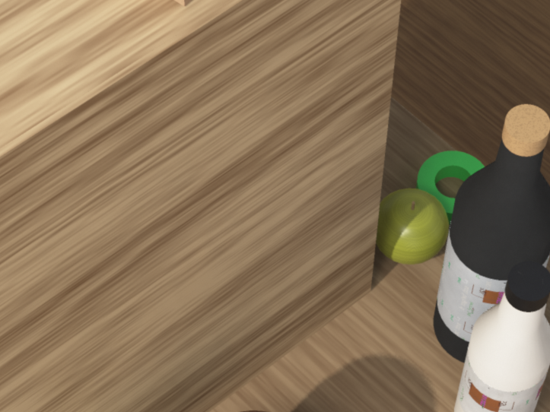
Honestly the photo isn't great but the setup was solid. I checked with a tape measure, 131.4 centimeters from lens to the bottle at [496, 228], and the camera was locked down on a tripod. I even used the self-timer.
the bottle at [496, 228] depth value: 131.4 centimeters
